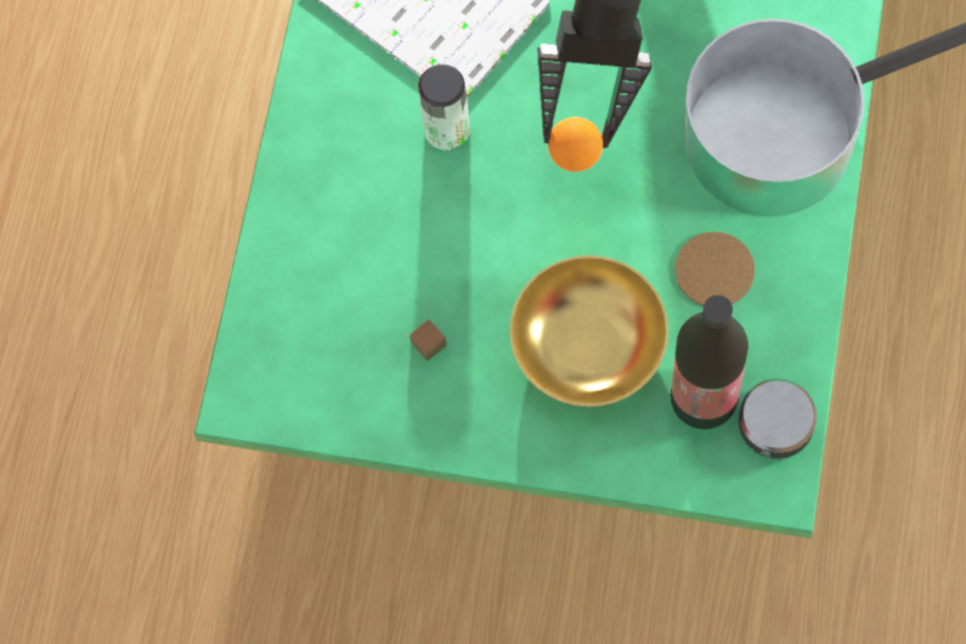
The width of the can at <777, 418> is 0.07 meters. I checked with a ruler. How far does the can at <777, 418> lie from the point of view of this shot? 2.3 meters.
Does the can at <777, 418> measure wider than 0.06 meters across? Yep.
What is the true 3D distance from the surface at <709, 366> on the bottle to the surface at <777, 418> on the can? 0.16 meters.
